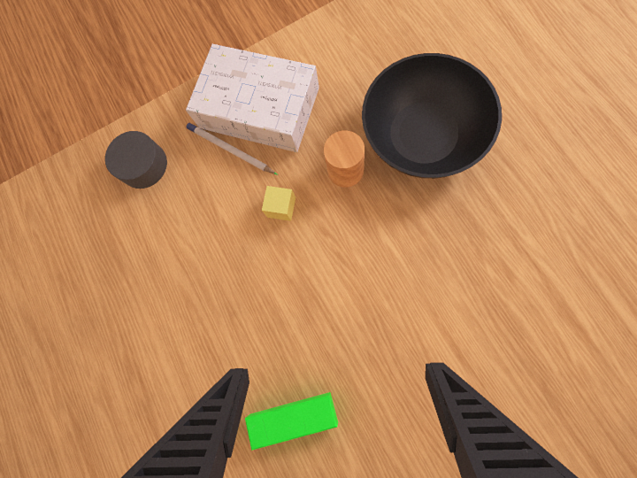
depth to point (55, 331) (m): 0.402
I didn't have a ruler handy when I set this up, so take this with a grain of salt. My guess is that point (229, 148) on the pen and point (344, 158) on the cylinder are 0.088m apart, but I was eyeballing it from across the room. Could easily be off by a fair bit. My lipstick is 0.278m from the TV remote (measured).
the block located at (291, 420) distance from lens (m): 0.344
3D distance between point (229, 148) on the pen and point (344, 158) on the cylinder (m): 0.132
